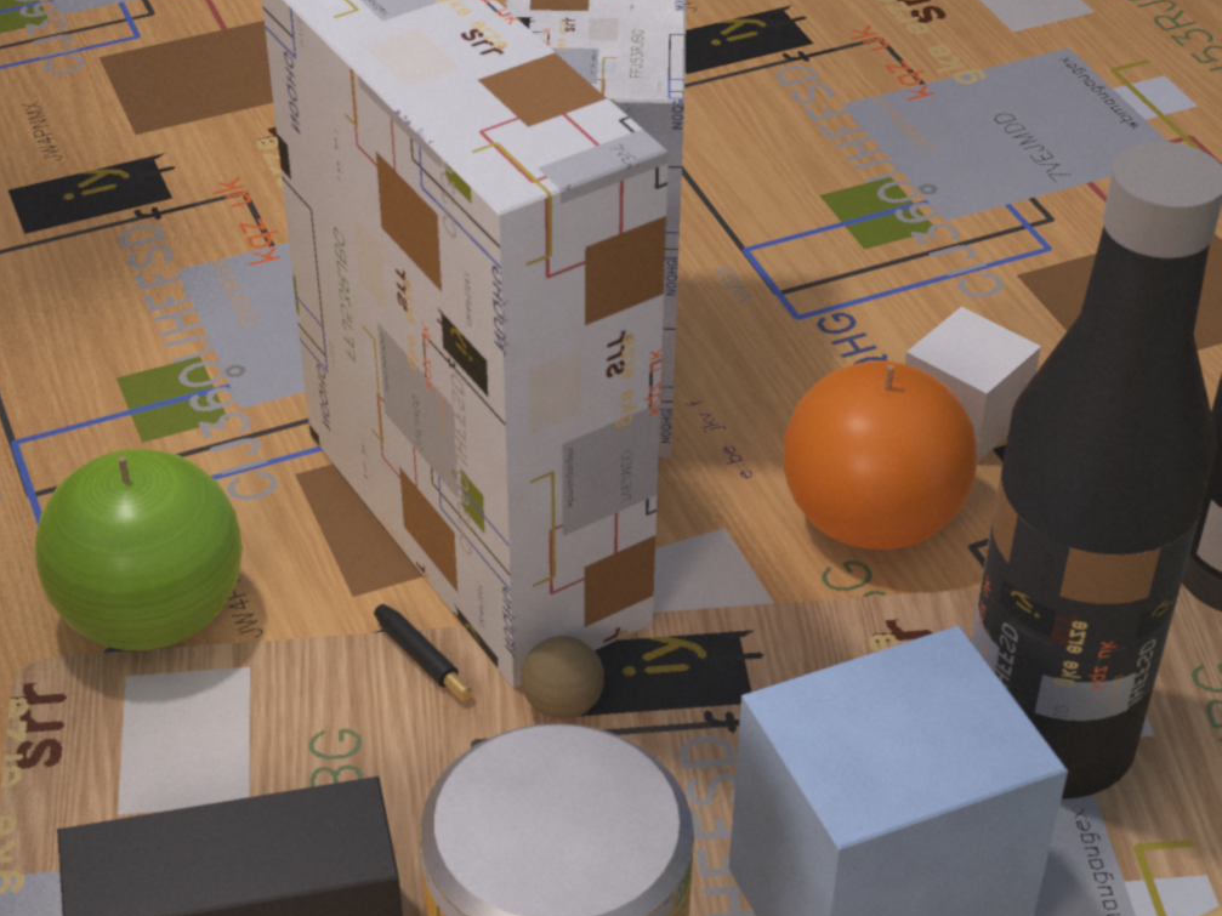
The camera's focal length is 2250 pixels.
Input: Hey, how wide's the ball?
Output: Roughly 28 millimetres.
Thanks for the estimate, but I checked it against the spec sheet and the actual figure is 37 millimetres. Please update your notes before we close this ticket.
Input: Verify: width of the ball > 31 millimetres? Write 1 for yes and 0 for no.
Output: 1
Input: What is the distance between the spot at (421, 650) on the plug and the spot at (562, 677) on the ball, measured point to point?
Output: Roughly 78 millimetres.
